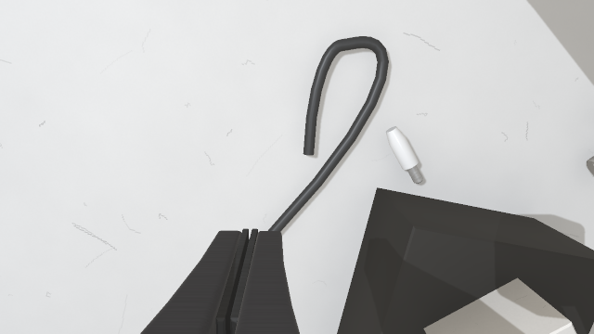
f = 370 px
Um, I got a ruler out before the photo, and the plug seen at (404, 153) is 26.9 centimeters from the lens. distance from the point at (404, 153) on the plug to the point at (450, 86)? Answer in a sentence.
The Euclidean distance from the point at (404, 153) on the plug to the point at (450, 86) measures 6.1 centimeters.
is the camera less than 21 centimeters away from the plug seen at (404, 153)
nope
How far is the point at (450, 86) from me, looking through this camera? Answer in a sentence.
Seen from the camera, the point at (450, 86) lies at a depth of 27.3 centimeters.
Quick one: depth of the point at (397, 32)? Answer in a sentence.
The range from the camera to the point at (397, 32) is 26.2 centimeters.
